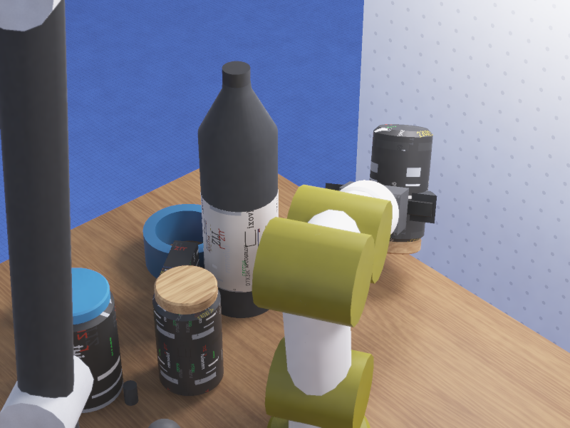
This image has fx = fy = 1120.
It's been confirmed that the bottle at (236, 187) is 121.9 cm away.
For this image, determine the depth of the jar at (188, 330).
The depth is 116.2 cm.
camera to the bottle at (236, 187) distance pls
Based on your figure, 121.9 cm.
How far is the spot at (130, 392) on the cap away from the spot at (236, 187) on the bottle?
It comes to 24.8 cm.
